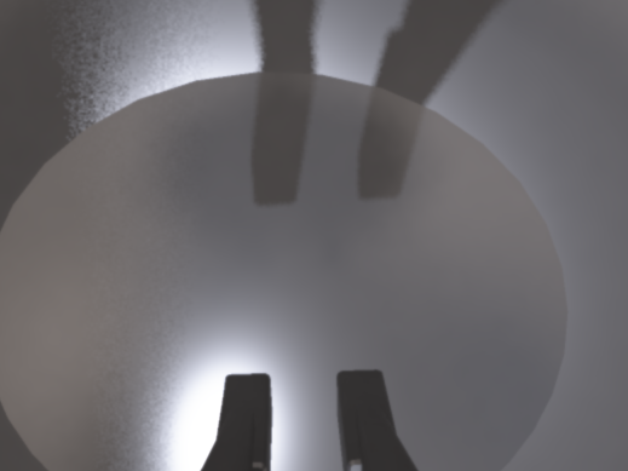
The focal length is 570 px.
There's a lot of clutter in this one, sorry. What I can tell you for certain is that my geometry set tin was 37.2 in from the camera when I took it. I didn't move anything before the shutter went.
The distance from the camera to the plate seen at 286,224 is 5 in.
